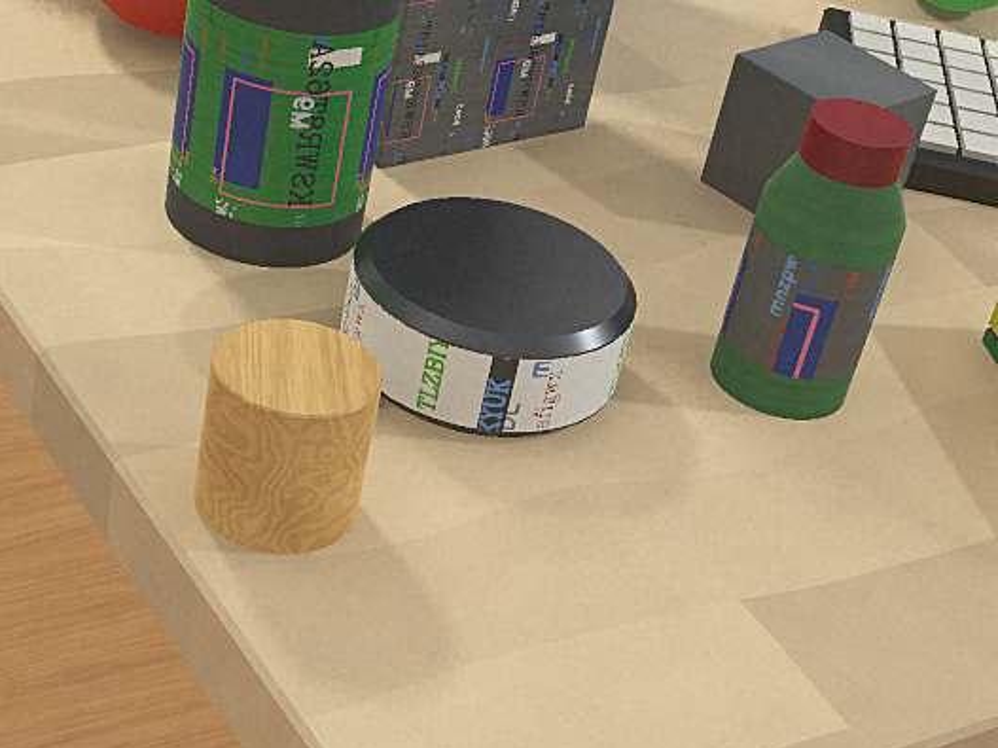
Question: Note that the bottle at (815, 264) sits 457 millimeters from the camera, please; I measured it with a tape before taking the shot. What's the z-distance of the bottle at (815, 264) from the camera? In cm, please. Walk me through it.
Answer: Distance from the camera ≈ 45.7 cm (given)
So the depth is 45.7 cm.
